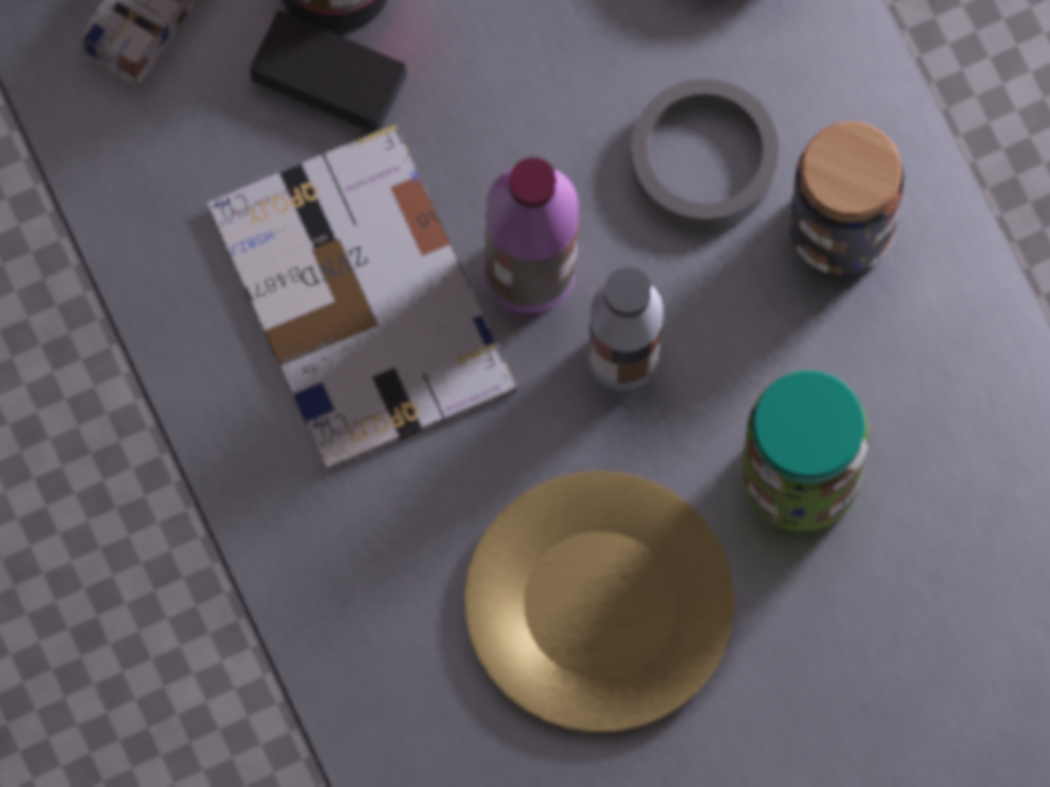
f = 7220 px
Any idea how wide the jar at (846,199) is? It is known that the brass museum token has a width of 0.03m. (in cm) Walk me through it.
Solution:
Distance ≈ 461.6 cm
Opposite edges: (794, 190), (898, 205)
Apparent size = √((898 − 794)² + (205 − 190)²) = 105 px
Actual size = distance × apparent size / focal length = 461.6 × 105 / 7220 = 6.7 cm
